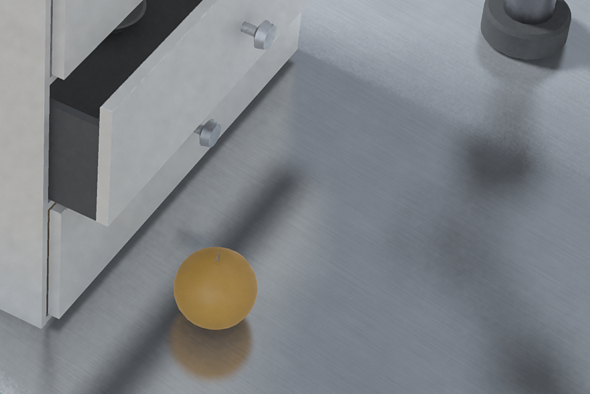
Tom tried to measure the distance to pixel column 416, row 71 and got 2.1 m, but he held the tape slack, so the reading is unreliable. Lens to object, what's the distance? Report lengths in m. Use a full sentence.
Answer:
Seen from the camera, pixel column 416, row 71 lies at a depth of 2.4 m.
